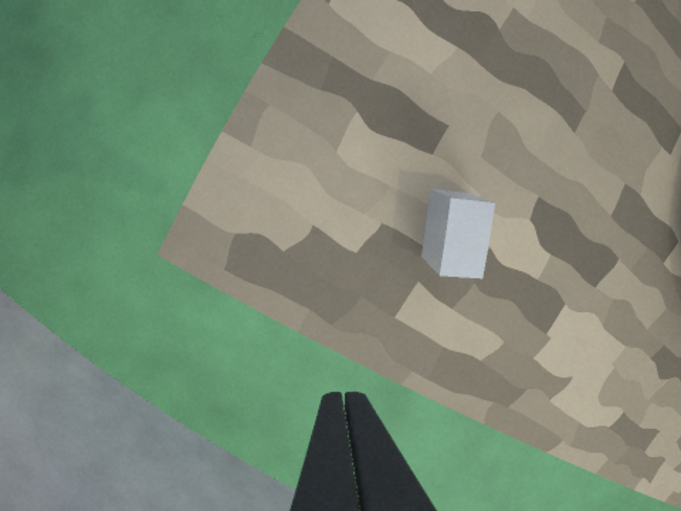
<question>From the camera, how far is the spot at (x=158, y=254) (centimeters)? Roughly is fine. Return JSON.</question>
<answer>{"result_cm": 23}</answer>
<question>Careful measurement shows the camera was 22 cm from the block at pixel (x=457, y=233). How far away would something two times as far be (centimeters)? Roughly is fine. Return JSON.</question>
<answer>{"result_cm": 44}</answer>
